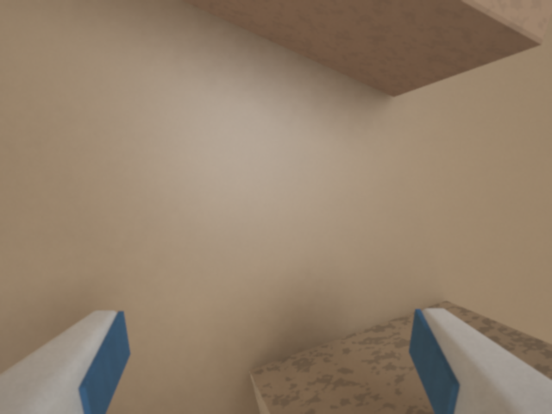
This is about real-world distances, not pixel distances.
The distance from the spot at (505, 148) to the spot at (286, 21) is 4.4 in.
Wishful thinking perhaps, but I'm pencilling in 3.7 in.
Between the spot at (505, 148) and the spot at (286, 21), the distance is 4.4 in.
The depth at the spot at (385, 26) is 4.7 in.
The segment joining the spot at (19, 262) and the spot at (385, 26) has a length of 5.2 in.
